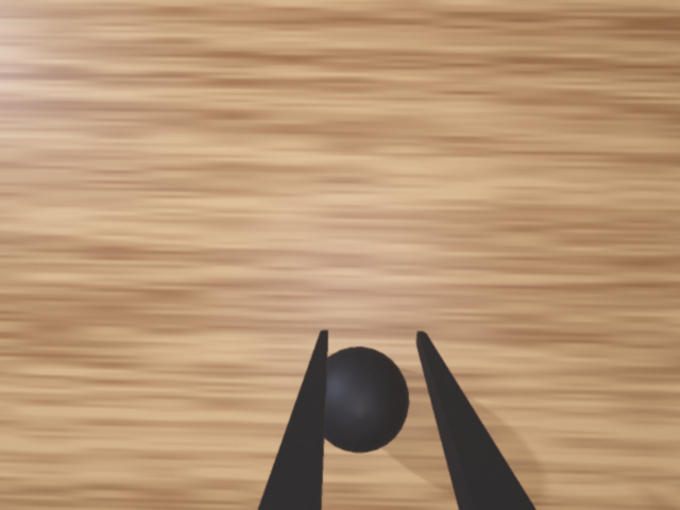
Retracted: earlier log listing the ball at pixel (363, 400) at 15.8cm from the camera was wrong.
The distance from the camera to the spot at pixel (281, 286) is 17.6cm.
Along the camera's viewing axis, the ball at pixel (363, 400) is 13.7cm out.
